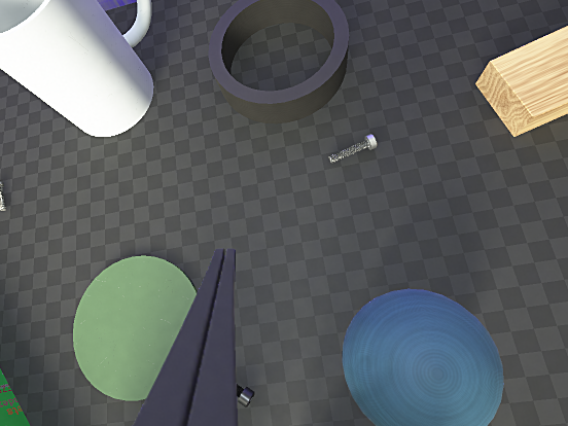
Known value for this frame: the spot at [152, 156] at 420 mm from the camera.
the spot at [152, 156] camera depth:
420 mm.
